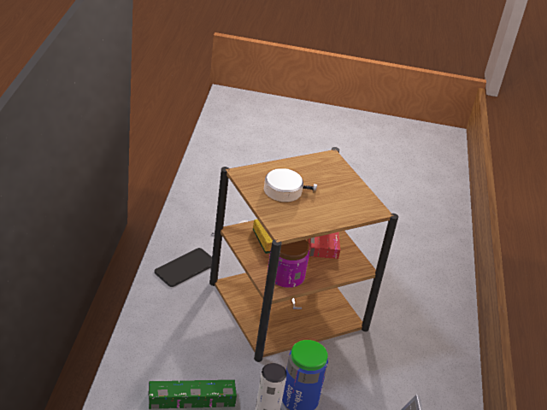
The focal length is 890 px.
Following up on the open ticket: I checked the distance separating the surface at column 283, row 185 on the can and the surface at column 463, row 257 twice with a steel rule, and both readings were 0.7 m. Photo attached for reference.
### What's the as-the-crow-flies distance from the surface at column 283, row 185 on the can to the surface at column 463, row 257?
No need to estimate: it's 0.7 m.

